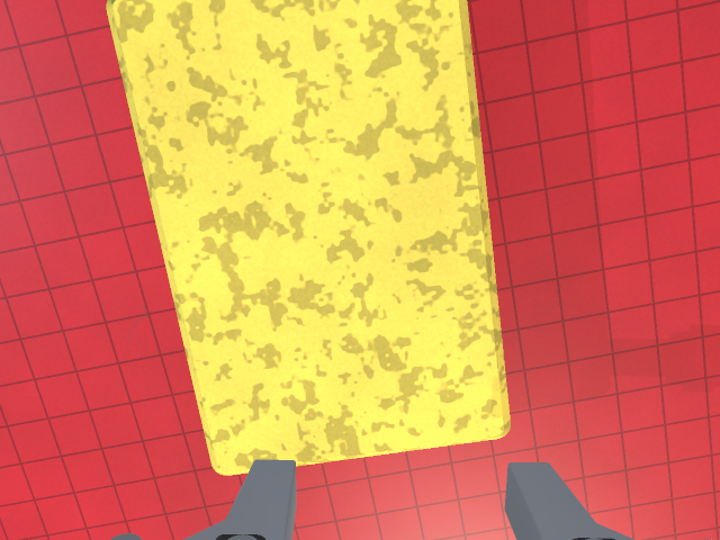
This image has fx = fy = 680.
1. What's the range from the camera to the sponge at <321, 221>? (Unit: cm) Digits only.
14.1
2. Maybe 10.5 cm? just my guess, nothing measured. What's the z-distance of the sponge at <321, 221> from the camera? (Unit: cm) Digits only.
14.1
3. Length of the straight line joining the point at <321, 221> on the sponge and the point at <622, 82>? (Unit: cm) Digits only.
8
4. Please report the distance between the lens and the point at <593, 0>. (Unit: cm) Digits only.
15.5
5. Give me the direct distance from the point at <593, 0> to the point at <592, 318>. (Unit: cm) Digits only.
7.7
